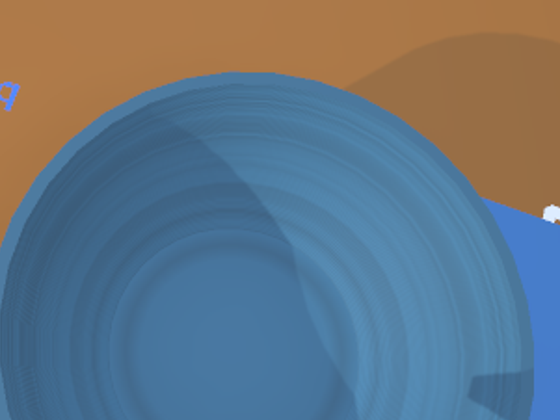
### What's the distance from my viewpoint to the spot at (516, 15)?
Roughly 28.9 centimetres.

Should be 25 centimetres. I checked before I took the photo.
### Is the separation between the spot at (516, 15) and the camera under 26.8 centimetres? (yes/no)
Yes.

